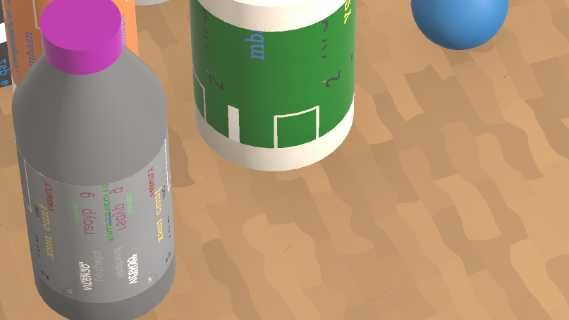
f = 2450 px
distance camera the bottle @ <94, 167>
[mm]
916 millimeters
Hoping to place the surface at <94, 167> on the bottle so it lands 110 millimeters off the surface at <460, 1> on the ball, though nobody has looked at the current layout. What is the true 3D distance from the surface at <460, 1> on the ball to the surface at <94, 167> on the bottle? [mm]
215 millimeters
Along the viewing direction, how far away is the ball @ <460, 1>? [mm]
1057 millimeters
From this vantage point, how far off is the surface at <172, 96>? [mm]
1072 millimeters
